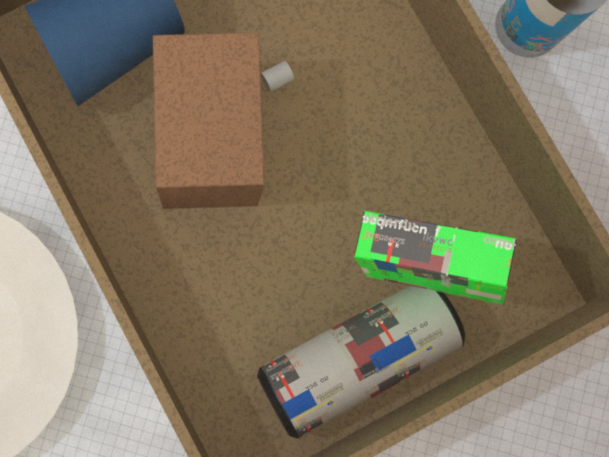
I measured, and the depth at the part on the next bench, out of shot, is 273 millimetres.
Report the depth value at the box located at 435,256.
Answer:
~517 millimetres
